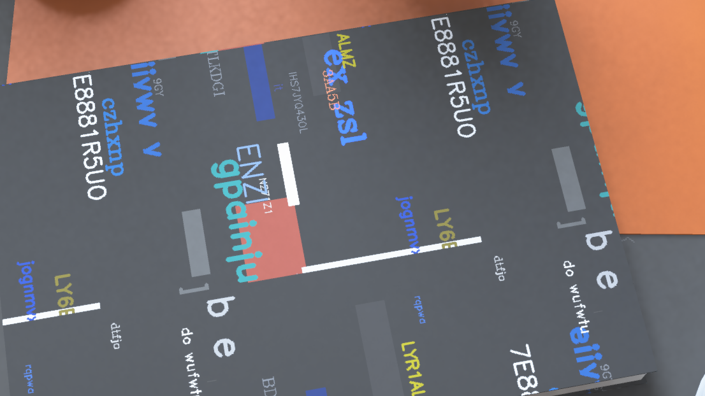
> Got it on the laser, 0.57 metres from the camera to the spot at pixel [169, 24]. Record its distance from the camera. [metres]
0.57 metres
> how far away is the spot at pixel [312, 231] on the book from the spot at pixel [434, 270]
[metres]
approx. 0.048 metres
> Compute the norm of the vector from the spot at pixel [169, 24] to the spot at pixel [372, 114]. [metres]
approx. 0.098 metres
